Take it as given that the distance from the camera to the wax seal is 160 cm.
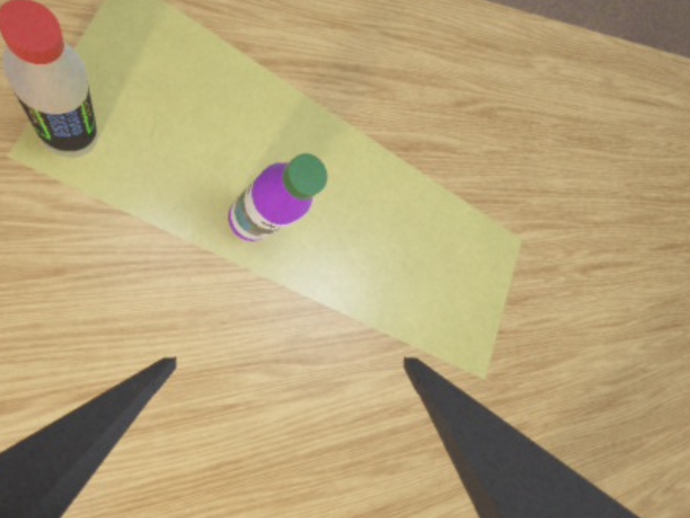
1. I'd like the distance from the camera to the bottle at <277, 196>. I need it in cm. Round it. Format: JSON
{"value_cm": 30}
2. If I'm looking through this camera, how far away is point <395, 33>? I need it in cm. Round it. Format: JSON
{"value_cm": 54}
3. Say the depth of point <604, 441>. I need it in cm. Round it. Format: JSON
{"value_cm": 65}
